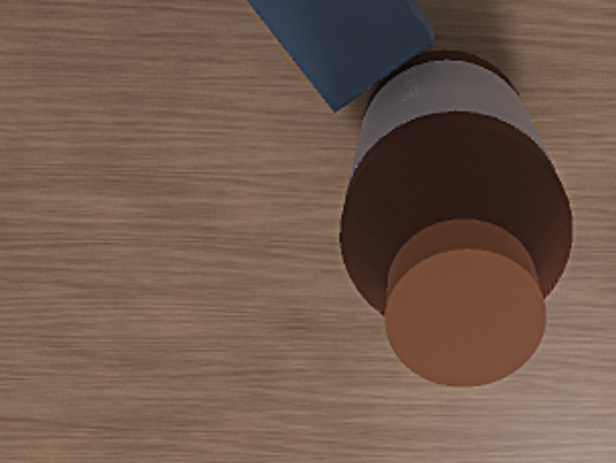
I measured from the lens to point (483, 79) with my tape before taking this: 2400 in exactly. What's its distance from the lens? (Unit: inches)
About 8 in, going by the photo. Is 2400 in a typo?
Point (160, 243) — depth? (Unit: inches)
11 in.
